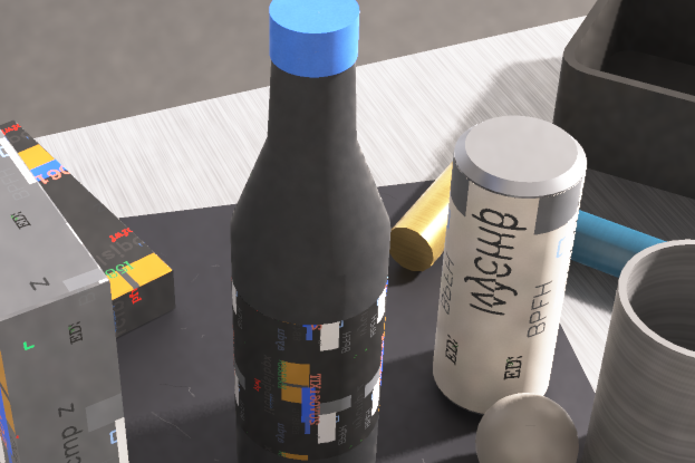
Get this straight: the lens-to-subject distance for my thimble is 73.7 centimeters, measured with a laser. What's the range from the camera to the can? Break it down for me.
Actual span: about 5.1 cm
Edge pixels: (444, 255), (566, 276)
Apparent span = sqrt((566 - 444)^2 + (276 - 255)^2) = 124 px
Focal length: about 1400 px
Distance from the camera = focal length * actual span / apparent span = 1400 * 5.1 / 124 = 57.6 cm
